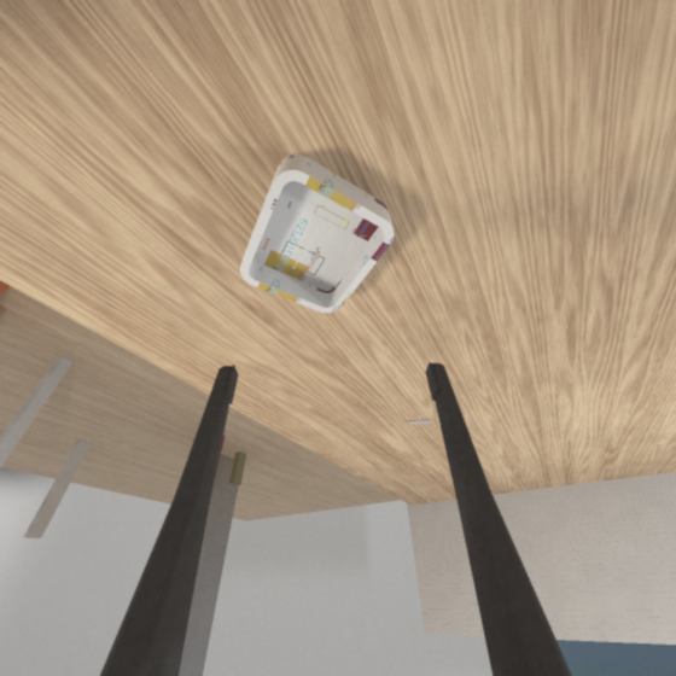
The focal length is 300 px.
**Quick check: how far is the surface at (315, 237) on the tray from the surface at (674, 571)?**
Around 96.1 centimeters

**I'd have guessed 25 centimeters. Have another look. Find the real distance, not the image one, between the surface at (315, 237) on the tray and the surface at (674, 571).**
Around 96.1 centimeters

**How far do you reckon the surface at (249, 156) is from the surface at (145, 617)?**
Around 21.1 centimeters

